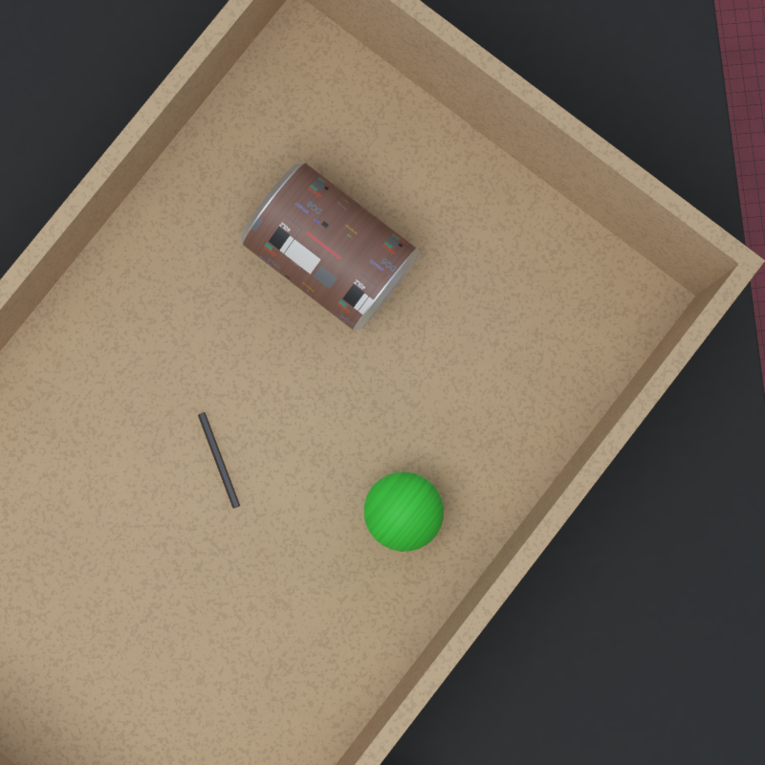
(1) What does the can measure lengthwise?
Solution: 11 centimetres.
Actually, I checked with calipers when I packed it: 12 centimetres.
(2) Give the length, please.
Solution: 12 centimetres.
